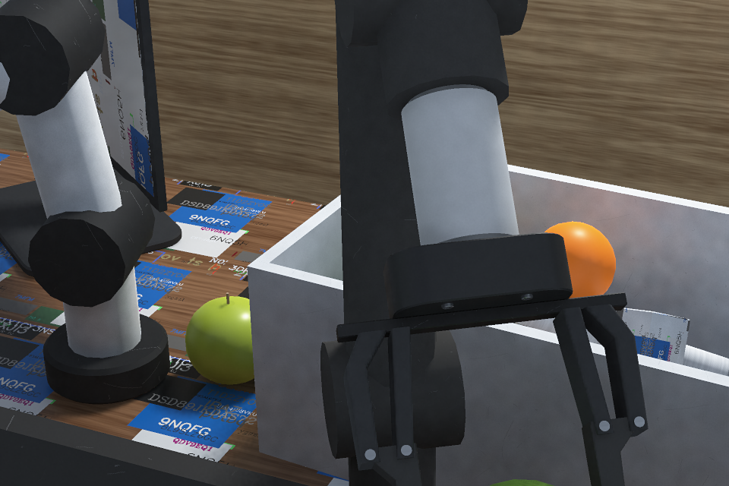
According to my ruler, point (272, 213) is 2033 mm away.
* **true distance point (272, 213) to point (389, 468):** 1278 mm
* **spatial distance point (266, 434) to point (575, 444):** 351 mm
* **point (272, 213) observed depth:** 2033 mm
